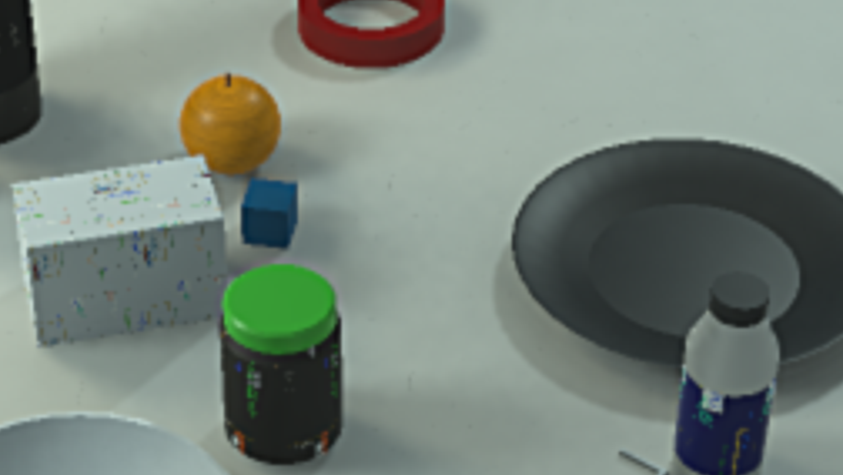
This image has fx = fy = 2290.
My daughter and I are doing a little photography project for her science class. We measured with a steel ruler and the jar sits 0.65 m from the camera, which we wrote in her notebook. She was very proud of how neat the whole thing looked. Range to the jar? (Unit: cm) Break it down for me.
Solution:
Distance = 65.0 cm, as given
So the depth is 65.0 cm.
